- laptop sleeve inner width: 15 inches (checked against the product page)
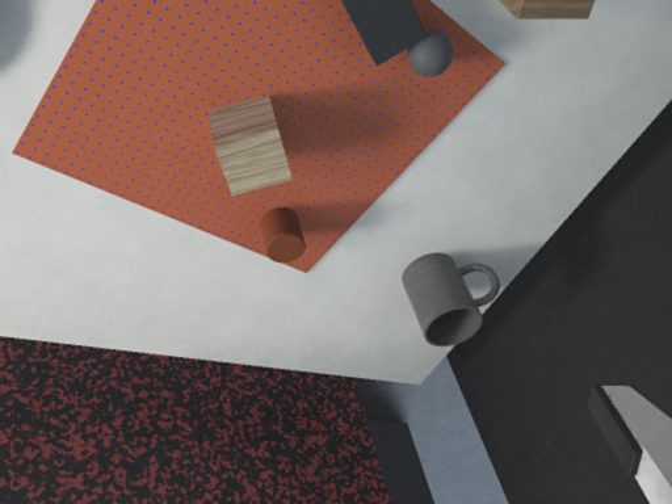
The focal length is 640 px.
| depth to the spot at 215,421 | 38 inches. |
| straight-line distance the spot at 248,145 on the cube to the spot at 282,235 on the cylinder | 5 inches. |
